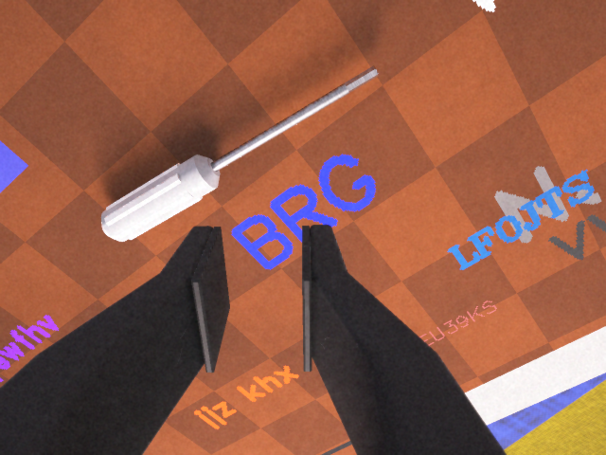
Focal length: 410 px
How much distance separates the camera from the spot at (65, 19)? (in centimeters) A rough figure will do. 12 centimeters
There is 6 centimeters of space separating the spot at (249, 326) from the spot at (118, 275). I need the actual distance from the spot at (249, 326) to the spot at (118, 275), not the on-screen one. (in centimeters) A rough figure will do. 6 centimeters
